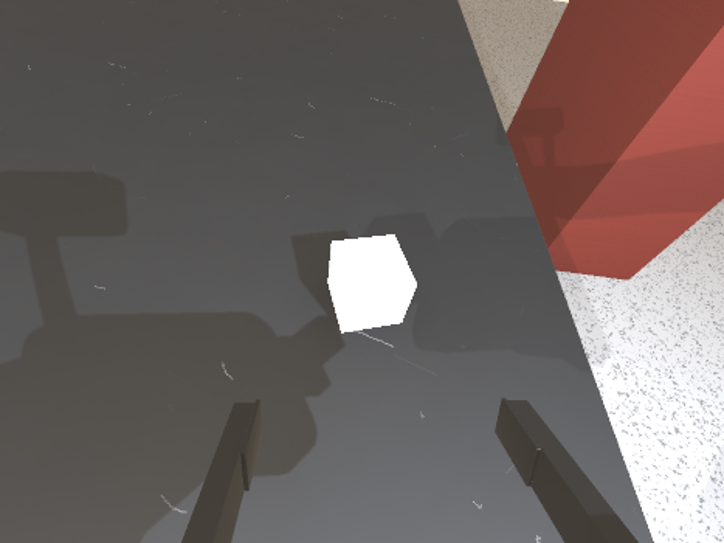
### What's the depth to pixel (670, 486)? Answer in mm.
864 mm or so.

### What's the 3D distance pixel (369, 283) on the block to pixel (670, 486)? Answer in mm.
Estimated: 1087 mm.

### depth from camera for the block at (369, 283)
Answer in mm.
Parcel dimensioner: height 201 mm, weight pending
The depth is 216 mm.

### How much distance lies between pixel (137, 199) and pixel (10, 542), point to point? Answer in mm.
Just about 242 mm.

